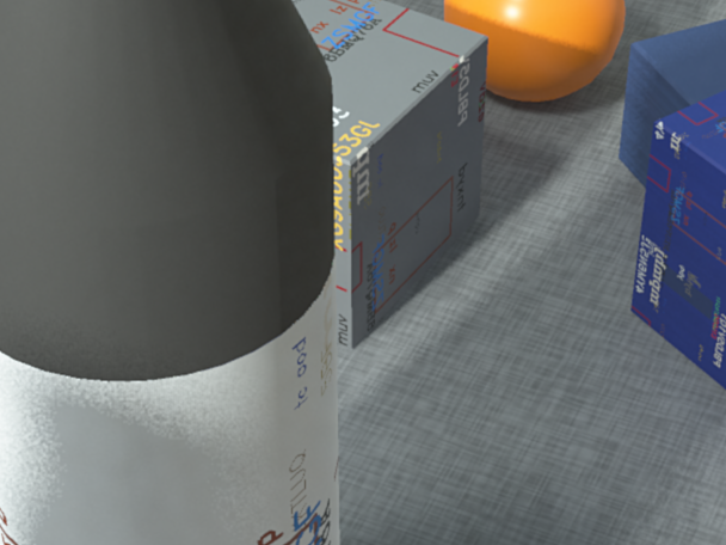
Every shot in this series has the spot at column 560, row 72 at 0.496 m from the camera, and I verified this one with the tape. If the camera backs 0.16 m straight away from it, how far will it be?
0.656 m

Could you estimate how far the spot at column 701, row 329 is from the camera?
~0.431 m

